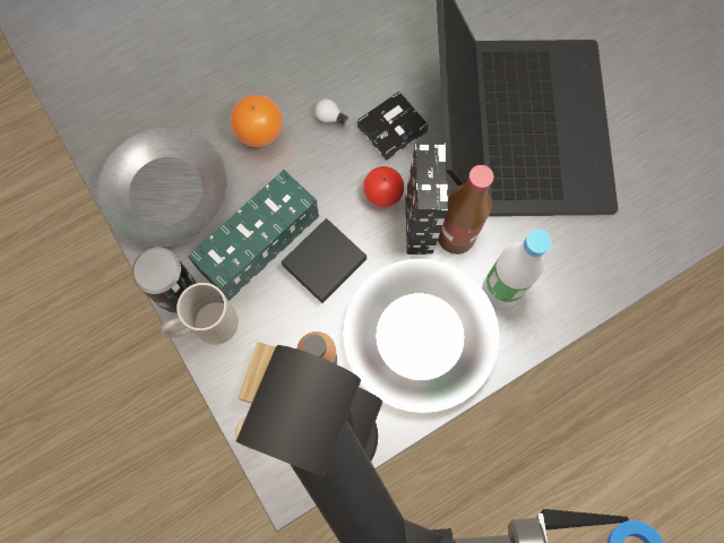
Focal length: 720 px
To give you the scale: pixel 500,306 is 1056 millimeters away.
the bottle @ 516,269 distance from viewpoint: 919 millimeters
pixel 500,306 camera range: 1056 millimeters
